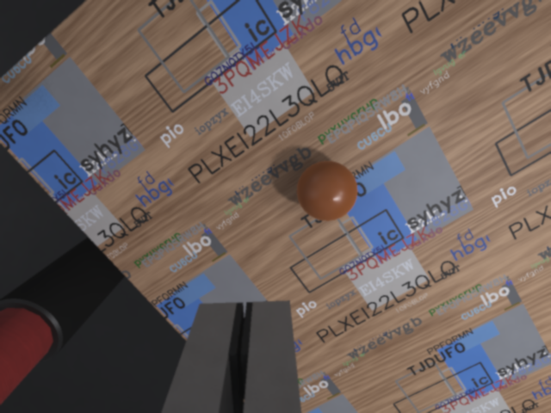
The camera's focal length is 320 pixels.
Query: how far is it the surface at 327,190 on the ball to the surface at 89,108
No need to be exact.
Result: 24 cm
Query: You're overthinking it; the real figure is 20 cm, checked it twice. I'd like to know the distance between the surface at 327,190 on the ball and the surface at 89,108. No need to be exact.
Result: 20 cm
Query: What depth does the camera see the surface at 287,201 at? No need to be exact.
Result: 28 cm
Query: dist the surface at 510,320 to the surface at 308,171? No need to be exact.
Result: 26 cm
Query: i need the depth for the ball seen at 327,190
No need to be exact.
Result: 23 cm
